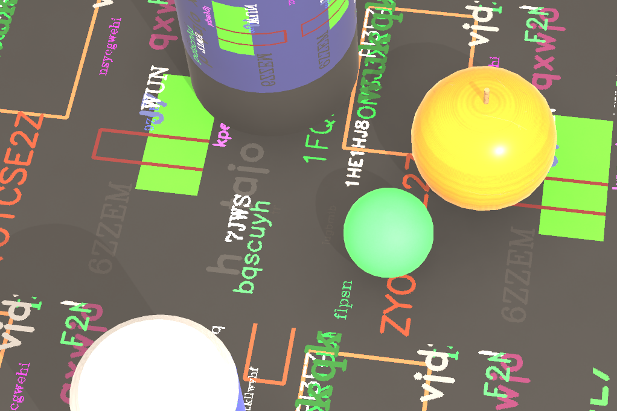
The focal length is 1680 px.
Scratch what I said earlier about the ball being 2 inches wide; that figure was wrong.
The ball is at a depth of 30.5 inches.
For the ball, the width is 1.6 inches.
